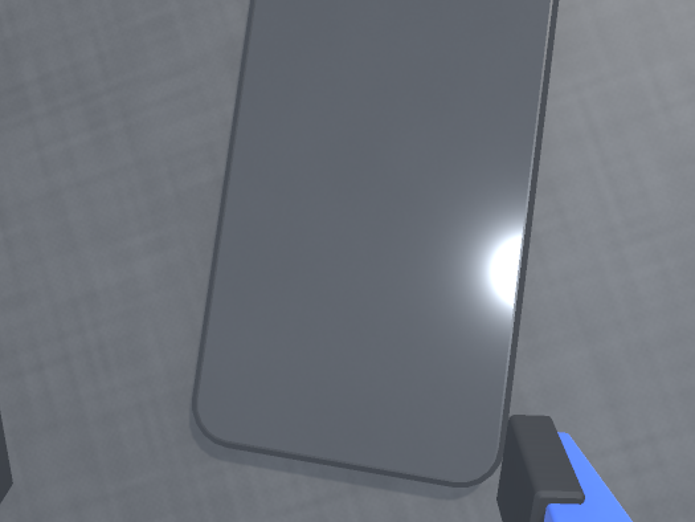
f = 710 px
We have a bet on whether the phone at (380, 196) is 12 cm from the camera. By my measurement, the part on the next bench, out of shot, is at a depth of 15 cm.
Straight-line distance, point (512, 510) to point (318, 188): 9 cm.
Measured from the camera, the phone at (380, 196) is 16 cm away.
